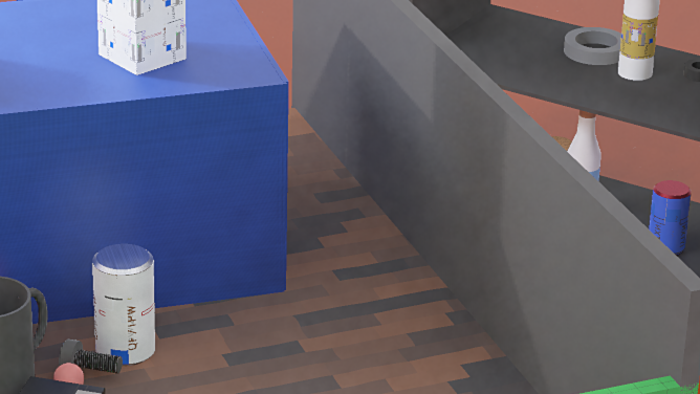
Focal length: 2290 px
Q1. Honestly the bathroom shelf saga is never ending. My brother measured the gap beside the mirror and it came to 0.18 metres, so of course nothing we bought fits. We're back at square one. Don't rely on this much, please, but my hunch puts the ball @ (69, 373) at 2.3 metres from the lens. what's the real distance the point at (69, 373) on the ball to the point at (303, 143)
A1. 0.67 metres

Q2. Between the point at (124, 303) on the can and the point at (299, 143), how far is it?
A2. 0.6 metres

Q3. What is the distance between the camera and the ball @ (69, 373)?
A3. 2.45 metres

